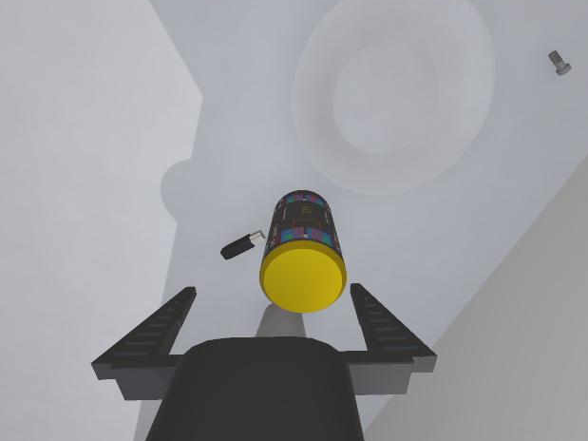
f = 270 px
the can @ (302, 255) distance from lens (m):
0.189
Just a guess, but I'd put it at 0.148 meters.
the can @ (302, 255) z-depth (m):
0.189
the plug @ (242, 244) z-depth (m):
0.313
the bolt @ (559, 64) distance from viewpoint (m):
0.235
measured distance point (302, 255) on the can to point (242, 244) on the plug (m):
0.14
